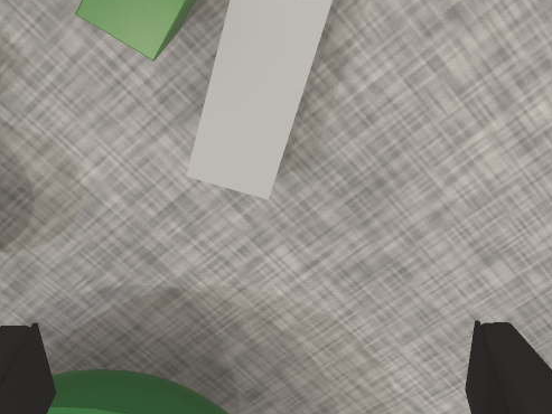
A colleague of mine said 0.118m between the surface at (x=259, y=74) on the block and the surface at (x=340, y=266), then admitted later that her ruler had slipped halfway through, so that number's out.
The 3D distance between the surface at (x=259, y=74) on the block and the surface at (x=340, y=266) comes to 0.097m.
